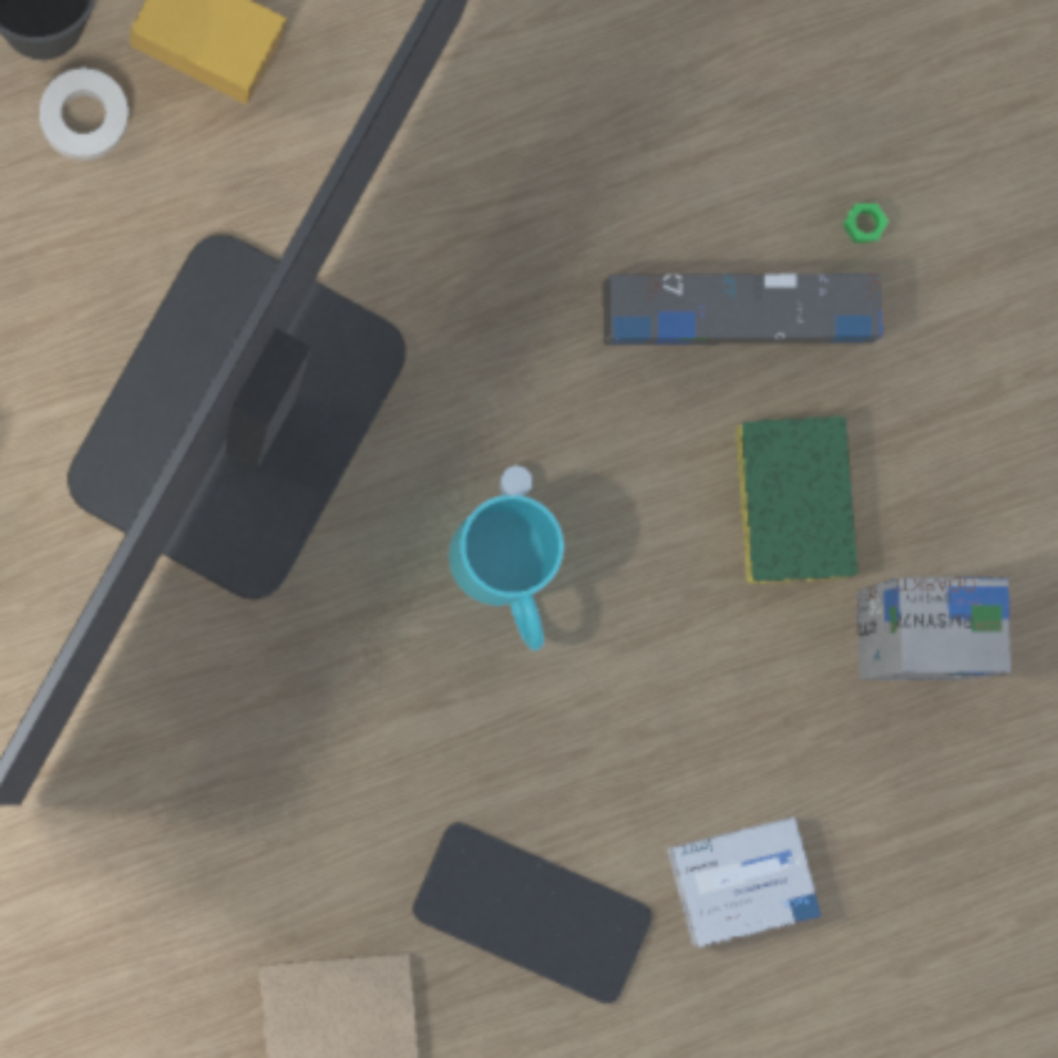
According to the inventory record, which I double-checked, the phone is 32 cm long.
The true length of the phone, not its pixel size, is 32 cm.
